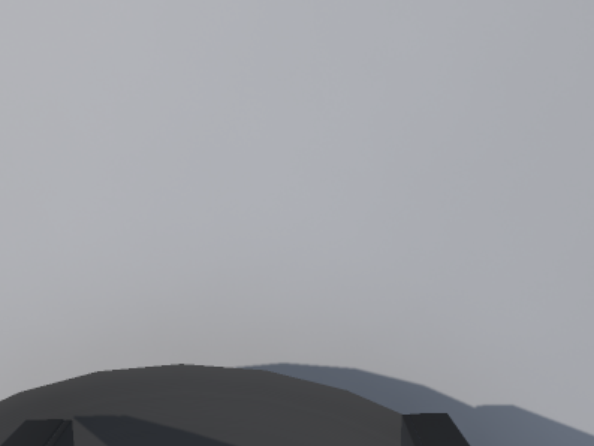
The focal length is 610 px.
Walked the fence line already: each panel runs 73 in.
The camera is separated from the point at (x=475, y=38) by 5.6 in.
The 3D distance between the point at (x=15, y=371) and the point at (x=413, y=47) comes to 5.1 in.
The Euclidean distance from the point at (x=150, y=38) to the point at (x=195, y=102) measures 0.7 in.
